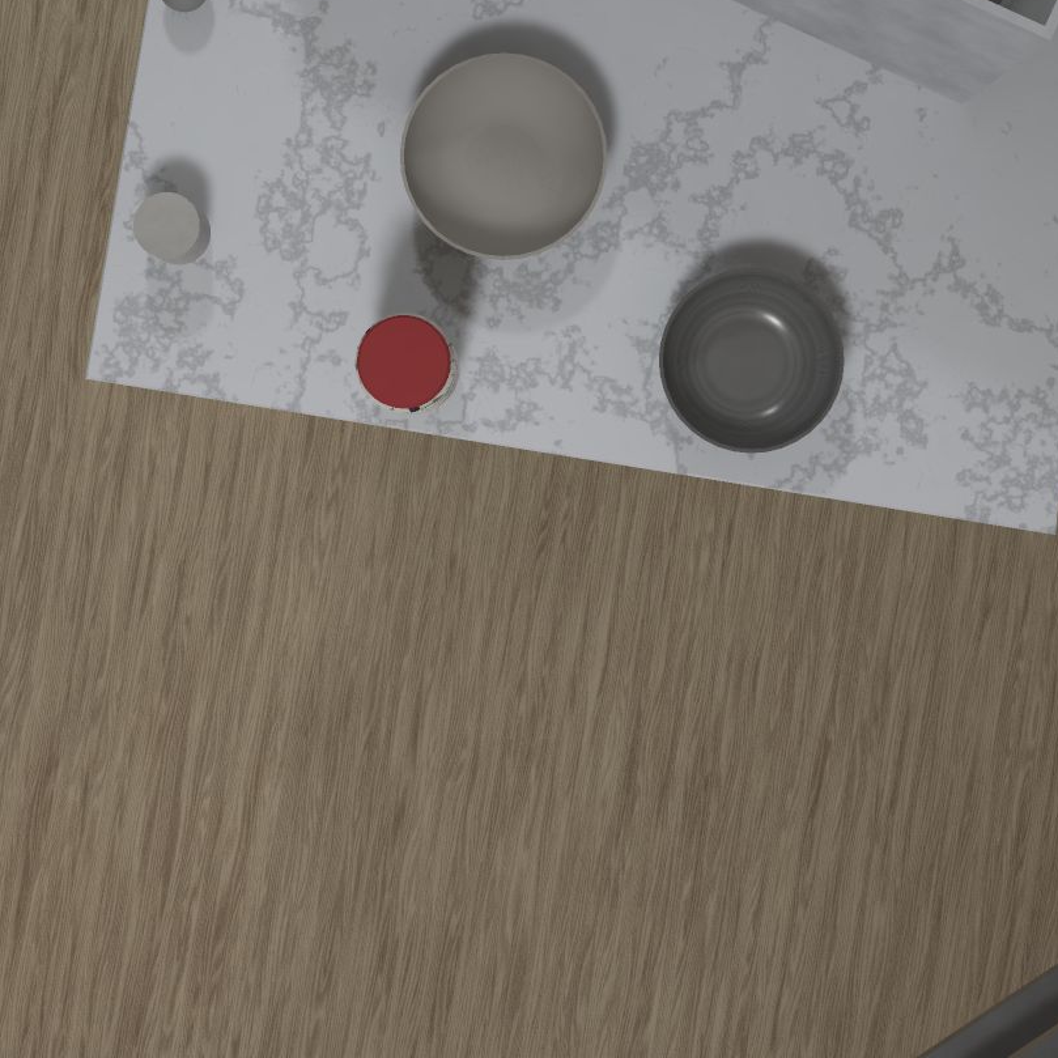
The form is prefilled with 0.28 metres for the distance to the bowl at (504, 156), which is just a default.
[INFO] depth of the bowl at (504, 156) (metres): 1.35
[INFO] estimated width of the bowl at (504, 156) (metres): 0.16
